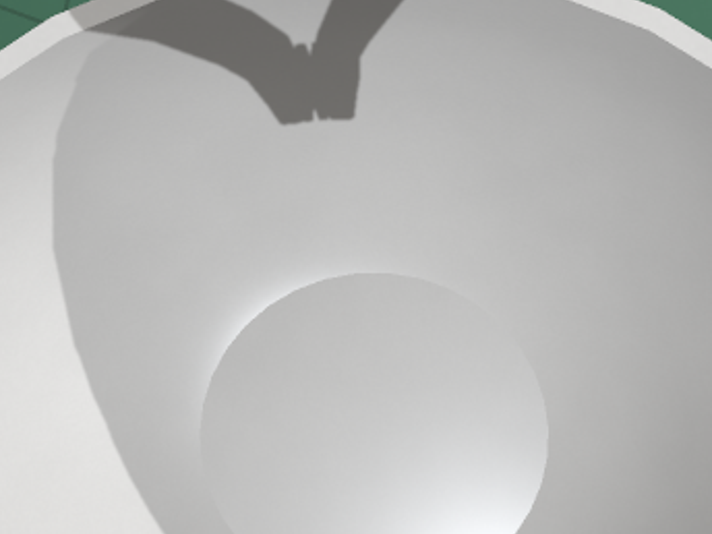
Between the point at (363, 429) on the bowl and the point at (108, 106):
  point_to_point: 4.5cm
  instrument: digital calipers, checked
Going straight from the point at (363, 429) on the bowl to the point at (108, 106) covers 4.5cm.
